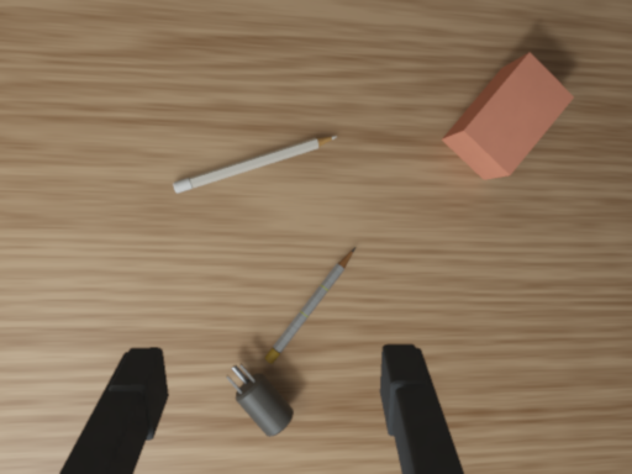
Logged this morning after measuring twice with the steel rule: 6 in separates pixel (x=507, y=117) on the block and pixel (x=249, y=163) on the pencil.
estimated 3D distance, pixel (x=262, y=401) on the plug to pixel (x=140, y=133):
7 in
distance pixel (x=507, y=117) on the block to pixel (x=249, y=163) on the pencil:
6 in
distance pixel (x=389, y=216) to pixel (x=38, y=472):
10 in
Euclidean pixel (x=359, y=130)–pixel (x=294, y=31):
3 in
